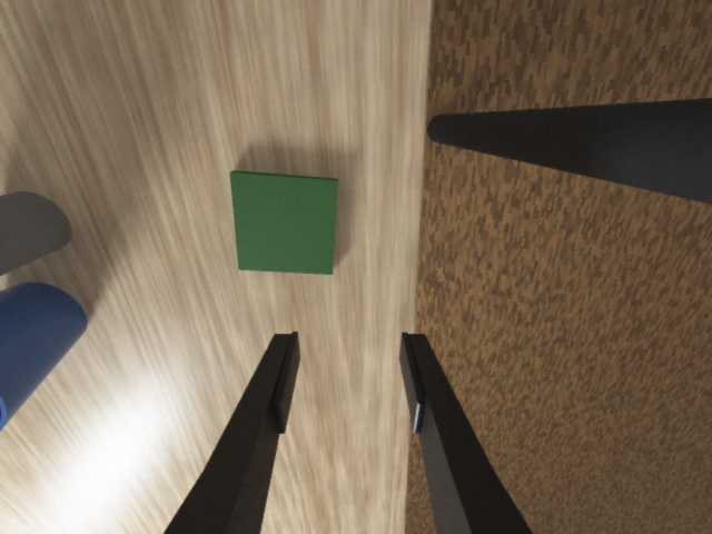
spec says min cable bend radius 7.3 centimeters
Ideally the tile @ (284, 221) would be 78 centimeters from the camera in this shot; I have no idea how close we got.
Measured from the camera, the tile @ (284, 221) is 22 centimeters away.
